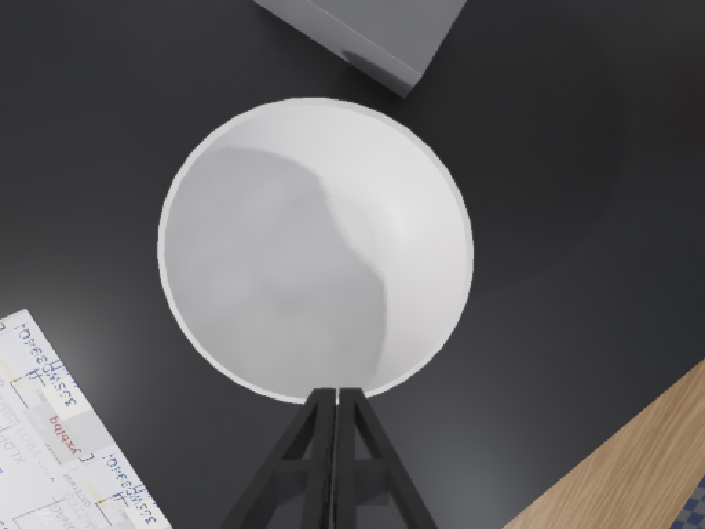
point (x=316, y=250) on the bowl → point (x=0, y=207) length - 0.177 meters
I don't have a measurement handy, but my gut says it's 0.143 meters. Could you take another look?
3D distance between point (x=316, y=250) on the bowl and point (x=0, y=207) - 0.177 meters
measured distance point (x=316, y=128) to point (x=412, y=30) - 0.061 meters
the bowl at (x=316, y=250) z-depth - 0.23 meters
